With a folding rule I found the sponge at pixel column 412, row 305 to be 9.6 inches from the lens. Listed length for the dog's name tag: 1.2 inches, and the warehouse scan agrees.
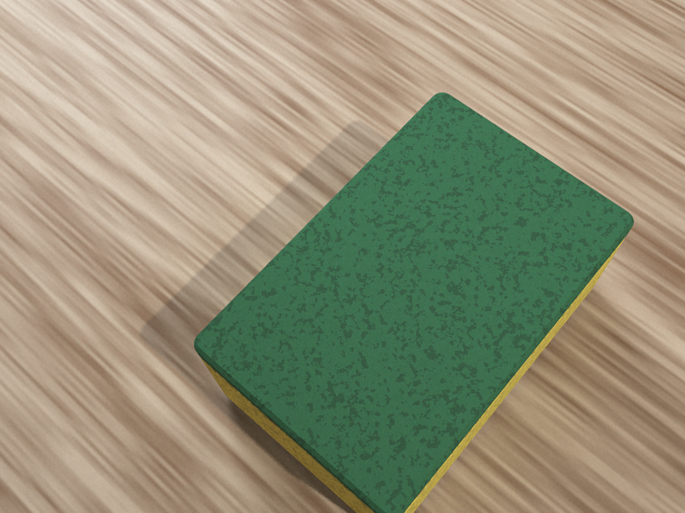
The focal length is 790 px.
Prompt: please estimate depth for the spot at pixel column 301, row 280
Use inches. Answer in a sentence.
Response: The depth is 9.8 inches.

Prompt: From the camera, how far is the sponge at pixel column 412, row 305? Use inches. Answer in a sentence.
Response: The camera is 9.6 inches from the sponge at pixel column 412, row 305.

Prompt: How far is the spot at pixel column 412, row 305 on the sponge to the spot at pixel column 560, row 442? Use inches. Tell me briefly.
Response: Straight line: 3.3 inches.

